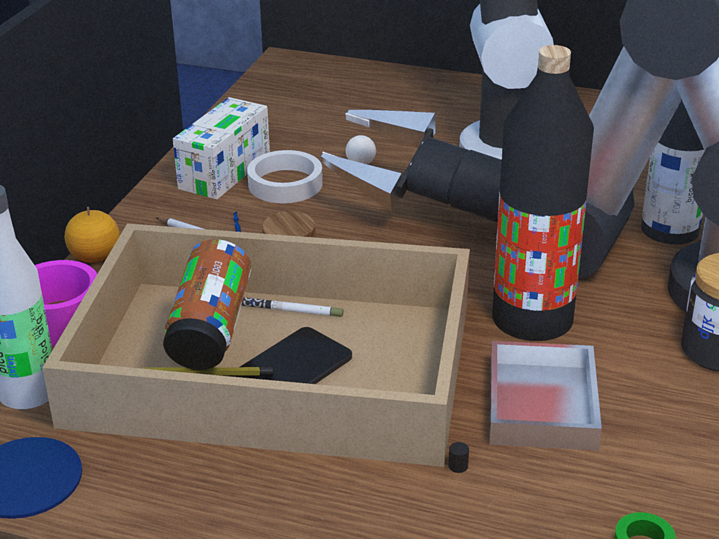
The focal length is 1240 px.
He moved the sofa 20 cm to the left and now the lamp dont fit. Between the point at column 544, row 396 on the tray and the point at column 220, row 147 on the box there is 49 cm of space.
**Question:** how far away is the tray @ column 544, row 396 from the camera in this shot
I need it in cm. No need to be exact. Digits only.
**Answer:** 111

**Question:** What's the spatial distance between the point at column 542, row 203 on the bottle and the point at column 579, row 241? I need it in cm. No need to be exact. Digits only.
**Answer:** 7

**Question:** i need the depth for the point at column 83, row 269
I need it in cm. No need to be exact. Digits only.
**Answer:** 122

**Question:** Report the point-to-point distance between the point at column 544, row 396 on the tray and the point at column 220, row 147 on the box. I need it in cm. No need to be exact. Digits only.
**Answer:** 49

